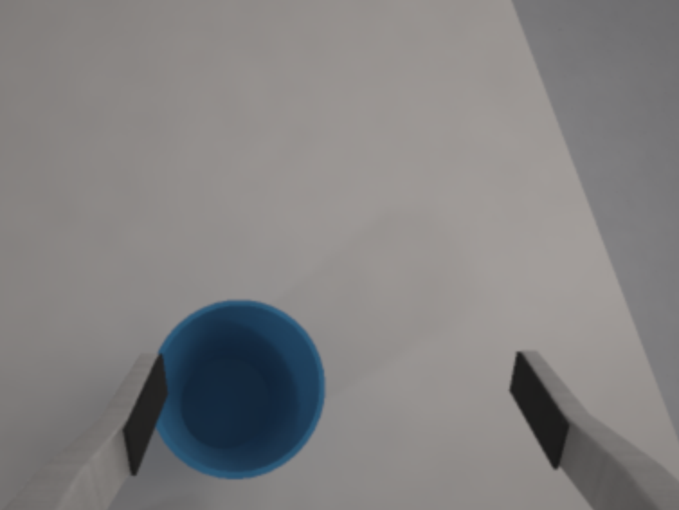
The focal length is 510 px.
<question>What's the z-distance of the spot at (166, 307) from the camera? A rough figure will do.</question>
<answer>0.33 m</answer>
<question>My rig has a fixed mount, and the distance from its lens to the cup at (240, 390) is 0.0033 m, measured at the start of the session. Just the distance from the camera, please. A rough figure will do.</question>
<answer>Roughly 0.32 m. The 0.0033 m figure must have the wrong number or unit.</answer>
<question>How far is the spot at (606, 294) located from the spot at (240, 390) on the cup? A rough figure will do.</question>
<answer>0.32 m</answer>
